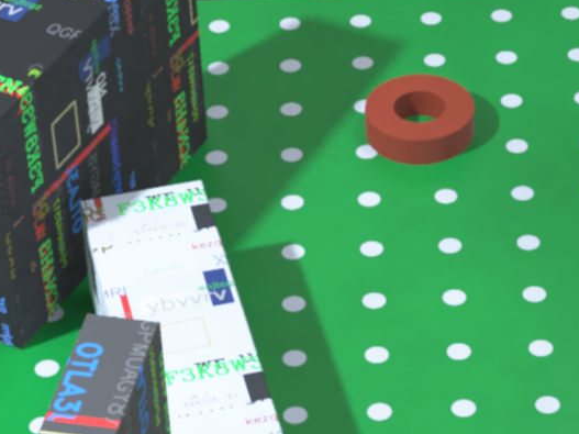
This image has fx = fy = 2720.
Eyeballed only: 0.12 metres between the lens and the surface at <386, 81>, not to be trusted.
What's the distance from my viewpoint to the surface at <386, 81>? 1.68 metres
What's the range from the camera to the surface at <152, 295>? 1.46 metres
